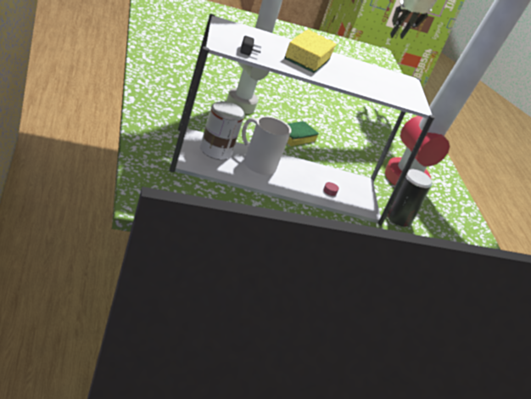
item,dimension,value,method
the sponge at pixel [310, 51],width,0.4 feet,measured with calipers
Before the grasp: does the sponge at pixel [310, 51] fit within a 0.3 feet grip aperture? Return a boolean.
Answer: false
